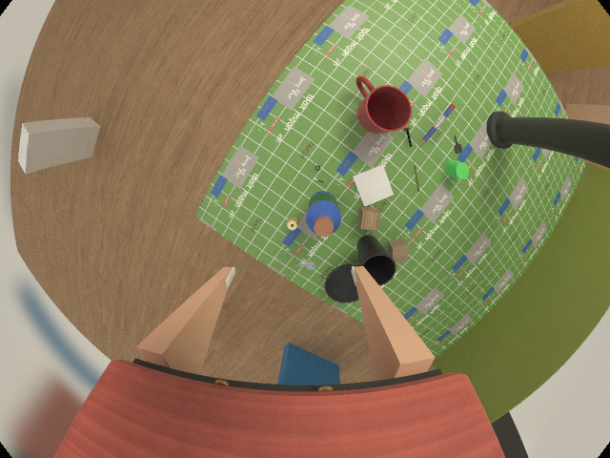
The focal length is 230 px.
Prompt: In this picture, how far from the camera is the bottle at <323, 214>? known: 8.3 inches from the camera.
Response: Depth: 8.3 inches.

